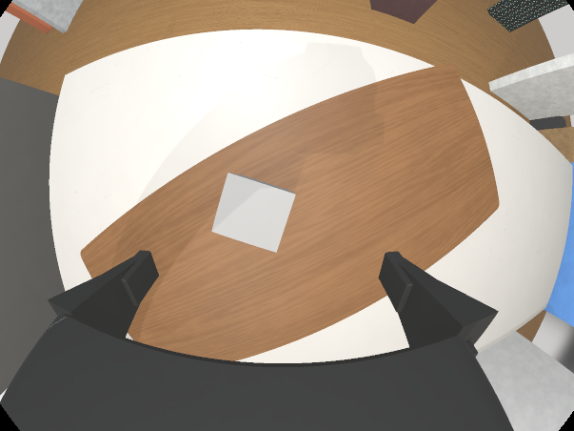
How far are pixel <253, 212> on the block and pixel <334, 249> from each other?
4.5 inches
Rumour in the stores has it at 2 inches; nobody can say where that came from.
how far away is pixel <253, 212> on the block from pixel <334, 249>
4.5 inches
